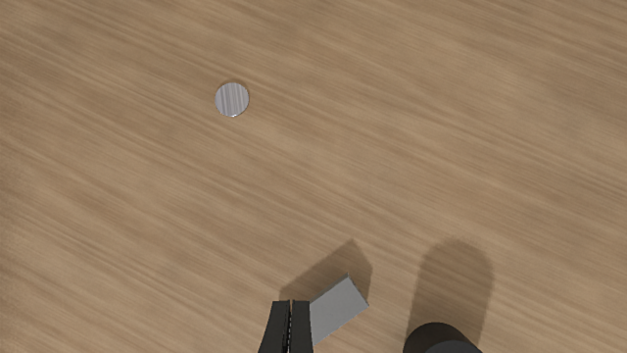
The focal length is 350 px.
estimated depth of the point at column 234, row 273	22.6cm
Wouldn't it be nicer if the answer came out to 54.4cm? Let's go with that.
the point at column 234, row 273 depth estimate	22.6cm
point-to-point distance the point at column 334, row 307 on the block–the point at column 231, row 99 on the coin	14.8cm
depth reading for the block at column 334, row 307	20.8cm
